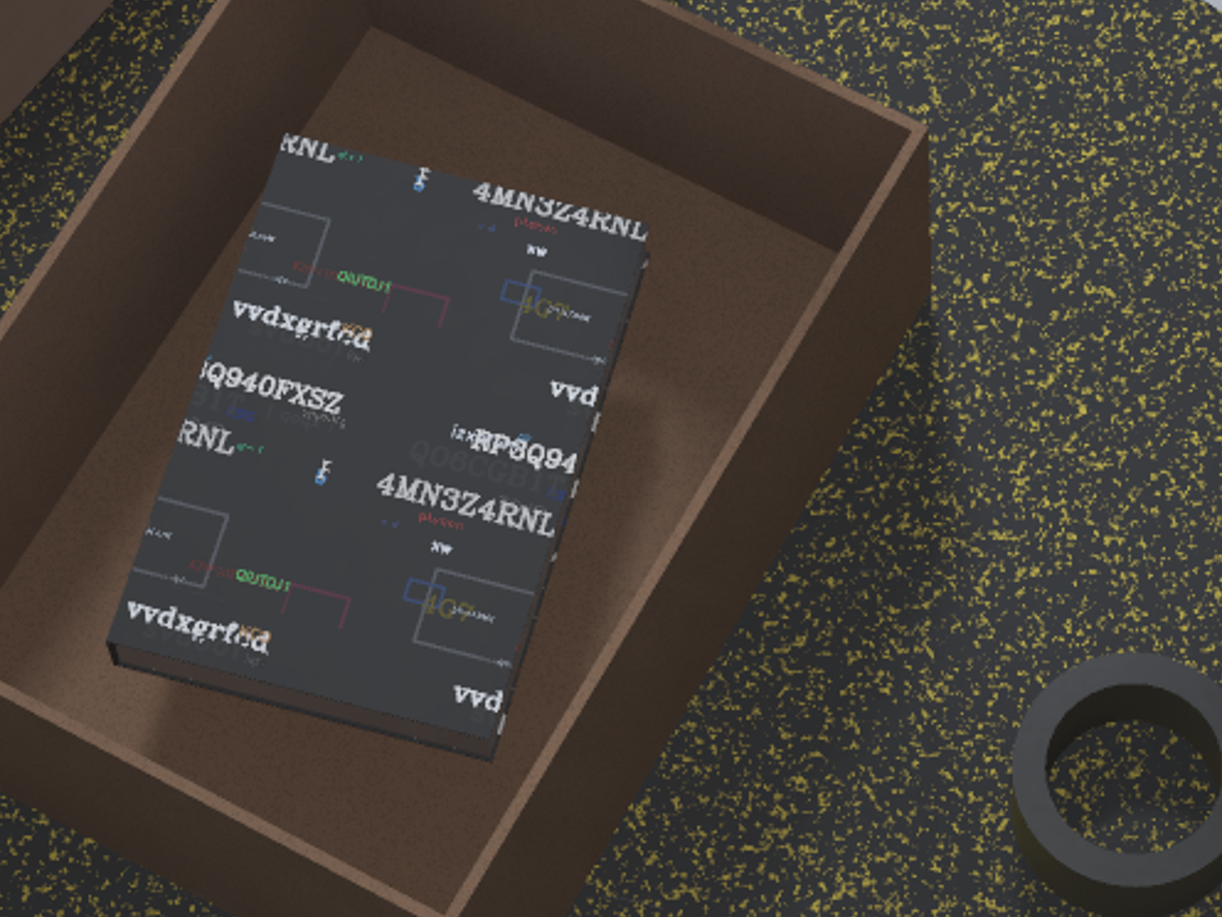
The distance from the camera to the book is 2.13 m.
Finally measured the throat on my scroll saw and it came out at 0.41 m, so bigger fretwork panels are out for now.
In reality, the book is 0.17 m wide.
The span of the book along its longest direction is 0.25 m.
